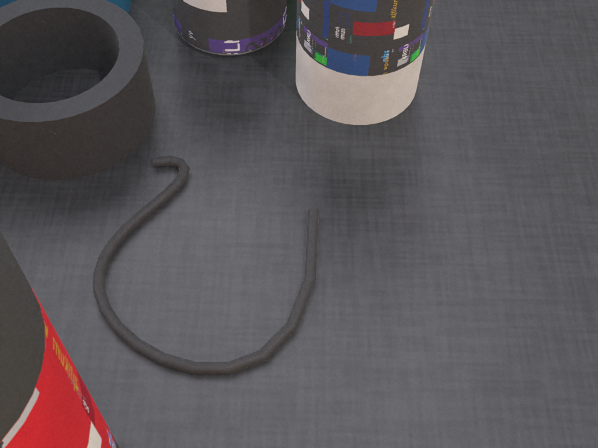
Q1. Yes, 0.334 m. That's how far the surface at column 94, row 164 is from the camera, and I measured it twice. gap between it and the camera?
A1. The stated value is 0.334 m.

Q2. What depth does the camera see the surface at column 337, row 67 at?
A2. Depth: 0.331 m.

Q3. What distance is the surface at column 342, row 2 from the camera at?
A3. The camera is 0.302 m from the surface at column 342, row 2.

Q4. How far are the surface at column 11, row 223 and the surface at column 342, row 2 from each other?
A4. Straight line: 0.167 m.

